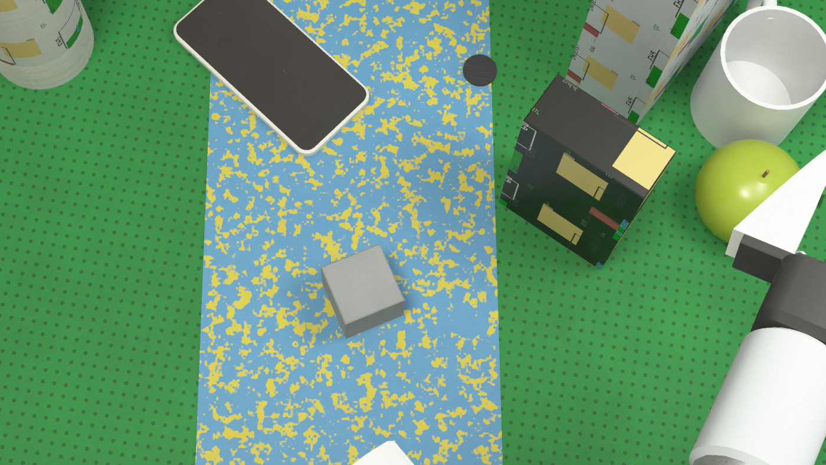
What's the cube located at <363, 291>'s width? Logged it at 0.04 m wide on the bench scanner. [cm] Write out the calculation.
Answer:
Physical size ≈ 4.0 cm (your figure)
There's nothing to calculate: the width is 4.0 cm.
